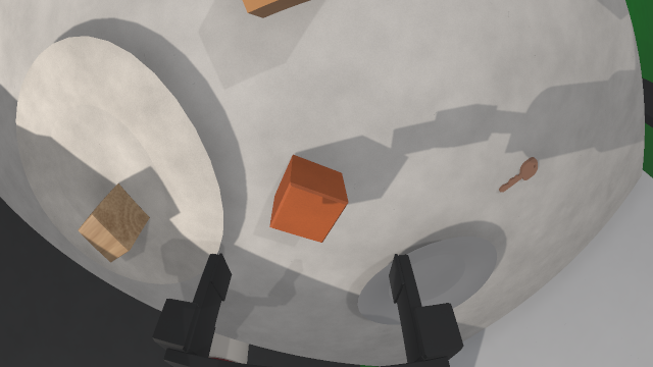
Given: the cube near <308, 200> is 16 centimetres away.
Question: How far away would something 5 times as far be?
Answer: It works out to 80 centimetres.

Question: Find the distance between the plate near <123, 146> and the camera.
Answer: The range from the camera to the plate near <123, 146> is 16.4 centimetres.

